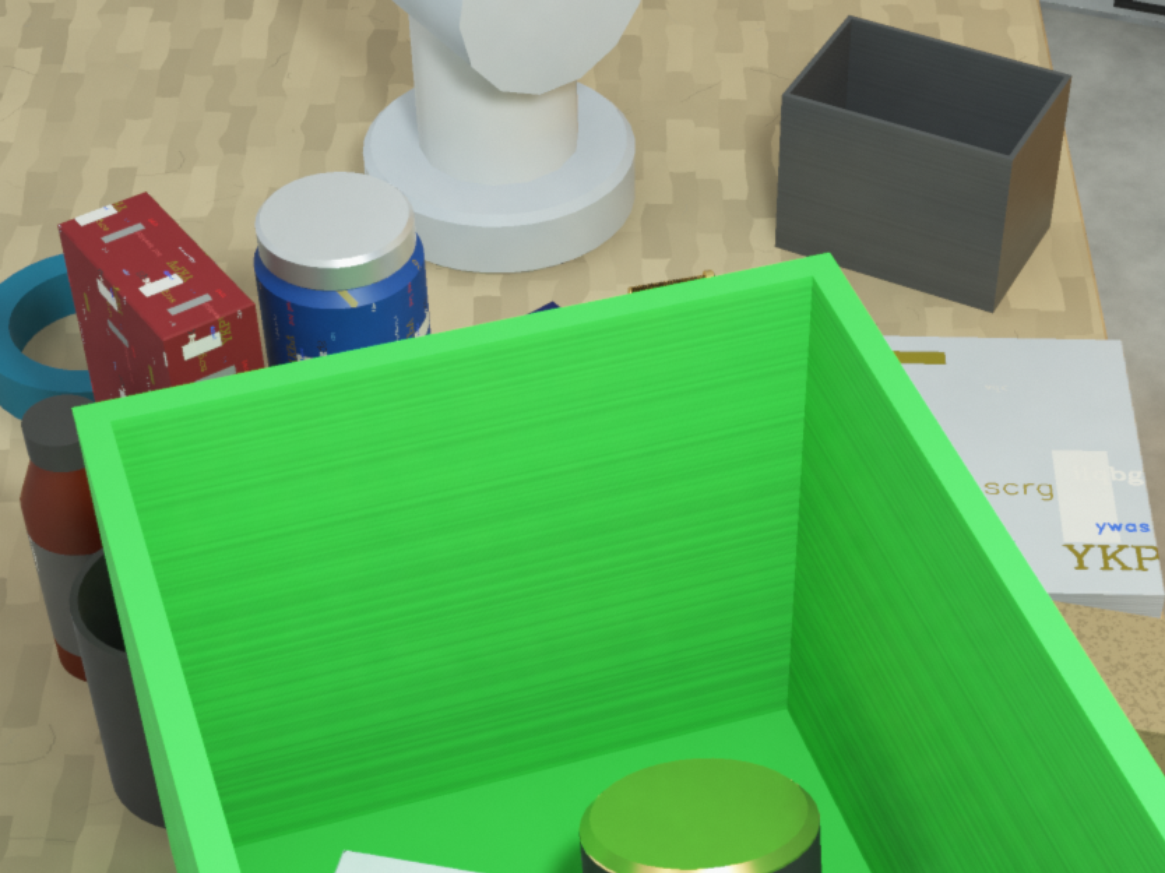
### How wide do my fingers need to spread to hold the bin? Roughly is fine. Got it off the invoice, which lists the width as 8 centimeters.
8 centimeters

